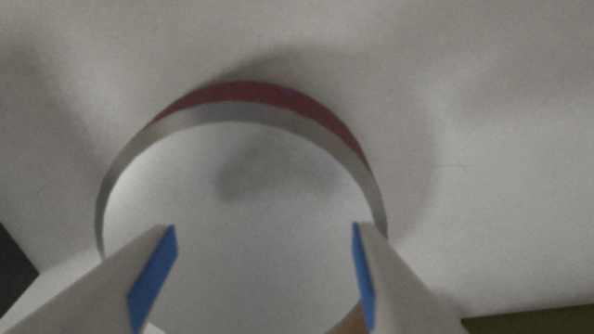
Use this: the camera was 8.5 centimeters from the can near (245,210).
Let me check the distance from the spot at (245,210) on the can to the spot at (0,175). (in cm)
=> 6.9 centimeters.
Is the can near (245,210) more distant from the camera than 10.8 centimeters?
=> No.
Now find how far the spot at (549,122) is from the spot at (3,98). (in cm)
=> 12.9 centimeters.
